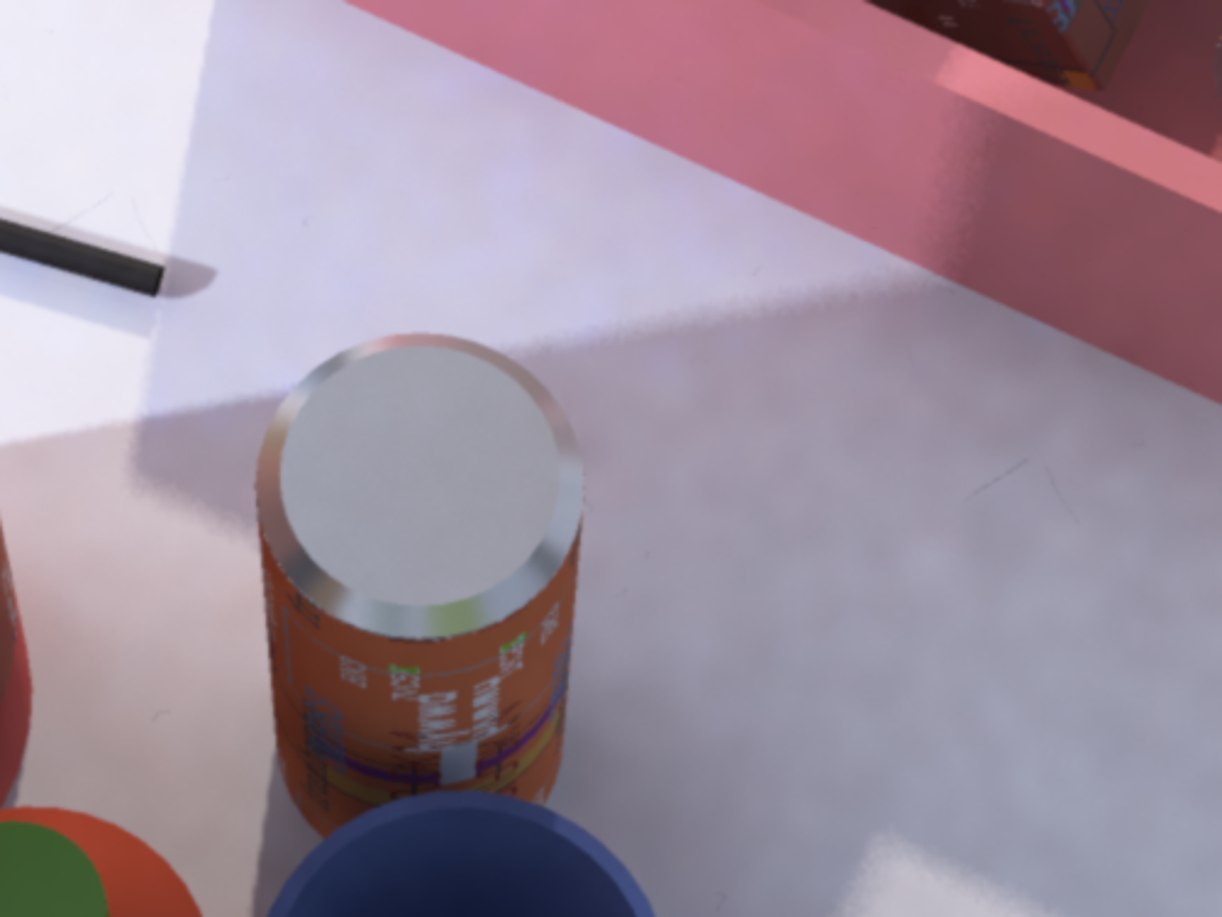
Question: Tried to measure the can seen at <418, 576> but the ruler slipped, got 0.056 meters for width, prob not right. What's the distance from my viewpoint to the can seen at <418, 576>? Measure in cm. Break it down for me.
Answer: True size ≈ 5.2 cm
Edge pixels: (263, 594), (577, 568)
Size in the image = √((577 - 263)² + (594 - 568)²) = 315 px
Focal length ≈ 5030 px
Depth = focal length · true size / size in the image = 5030 · 5.2 / 315 = 83.0 cm
